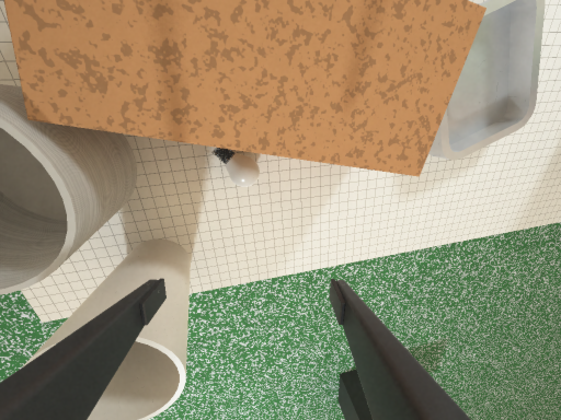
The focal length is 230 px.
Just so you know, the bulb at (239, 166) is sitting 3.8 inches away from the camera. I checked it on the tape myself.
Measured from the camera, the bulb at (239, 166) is 3.8 inches away.
